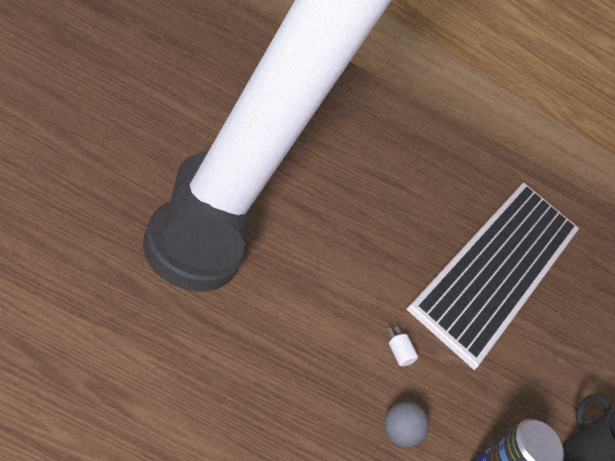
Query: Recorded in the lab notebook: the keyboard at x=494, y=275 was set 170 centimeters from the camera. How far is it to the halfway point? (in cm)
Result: 85 centimeters
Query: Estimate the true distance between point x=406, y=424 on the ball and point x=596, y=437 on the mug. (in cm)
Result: approx. 37.7 centimeters
